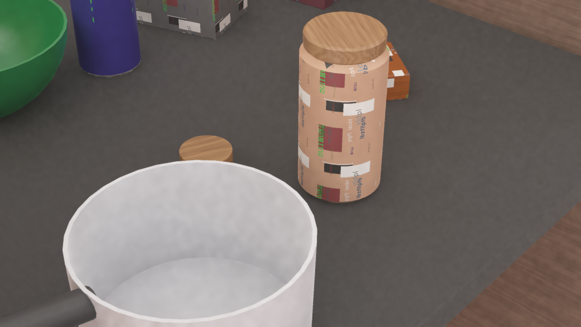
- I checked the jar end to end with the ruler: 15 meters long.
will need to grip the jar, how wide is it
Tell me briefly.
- 0.07 meters
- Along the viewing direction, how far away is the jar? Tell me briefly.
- That's 0.74 meters.
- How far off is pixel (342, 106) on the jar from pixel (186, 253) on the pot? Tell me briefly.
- About 0.17 meters apart.
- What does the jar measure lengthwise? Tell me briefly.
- About 0.16 meters, going by the photo. Is 15 meters a typo?
